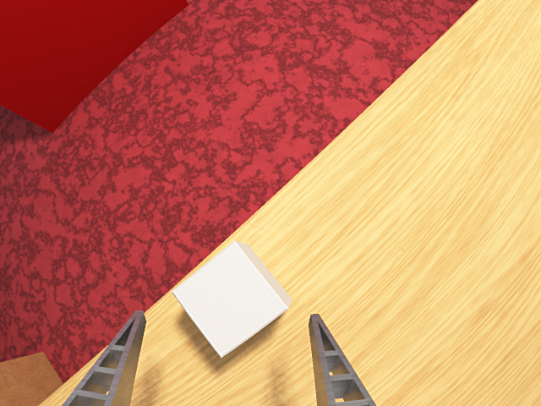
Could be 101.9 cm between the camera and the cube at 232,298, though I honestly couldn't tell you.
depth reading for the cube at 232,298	15.6 cm
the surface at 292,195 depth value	20.4 cm
